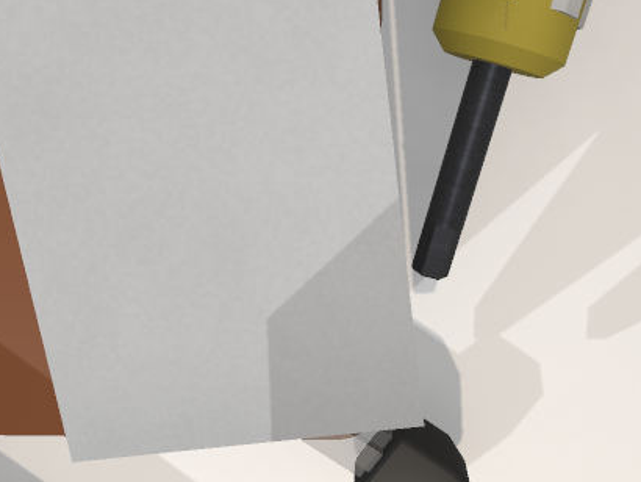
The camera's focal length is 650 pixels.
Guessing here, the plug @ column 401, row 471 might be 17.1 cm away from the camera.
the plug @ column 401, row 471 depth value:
13.1 cm
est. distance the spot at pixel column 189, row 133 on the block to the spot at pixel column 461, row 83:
6.6 cm
